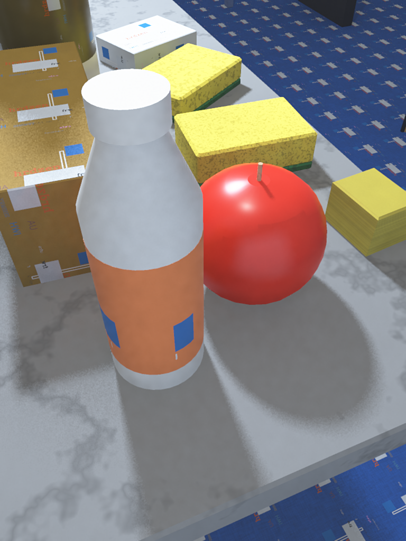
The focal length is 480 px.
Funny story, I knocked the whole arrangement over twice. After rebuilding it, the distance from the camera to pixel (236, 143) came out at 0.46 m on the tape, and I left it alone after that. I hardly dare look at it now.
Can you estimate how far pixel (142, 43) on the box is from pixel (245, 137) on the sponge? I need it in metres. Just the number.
0.28

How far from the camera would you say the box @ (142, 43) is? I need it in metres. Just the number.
0.65

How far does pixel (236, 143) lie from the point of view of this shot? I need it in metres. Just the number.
0.46

